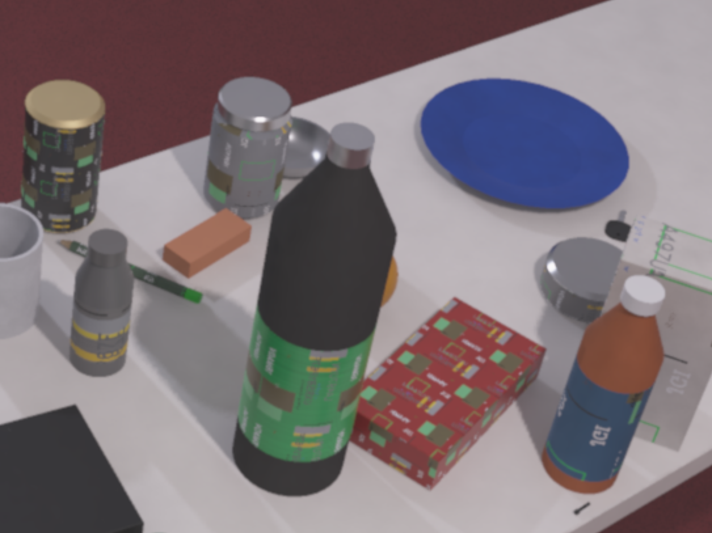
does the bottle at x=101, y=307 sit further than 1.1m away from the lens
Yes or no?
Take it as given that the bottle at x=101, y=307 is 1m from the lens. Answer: No.
